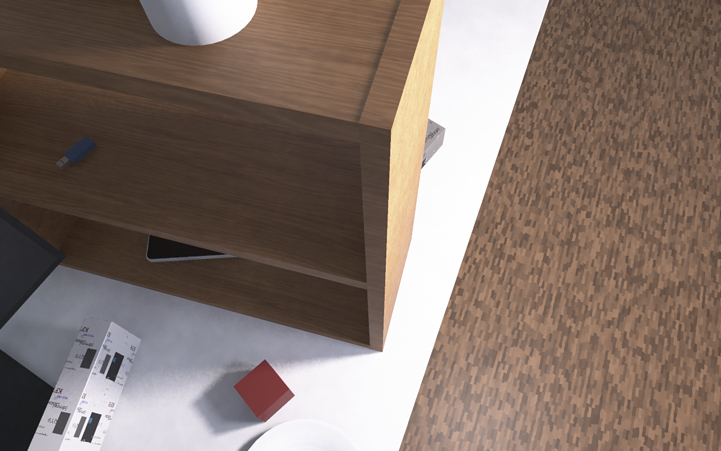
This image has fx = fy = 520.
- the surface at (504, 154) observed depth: 1810 mm.
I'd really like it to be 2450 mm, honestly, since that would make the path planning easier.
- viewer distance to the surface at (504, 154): 1810 mm.
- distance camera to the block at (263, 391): 643 mm.
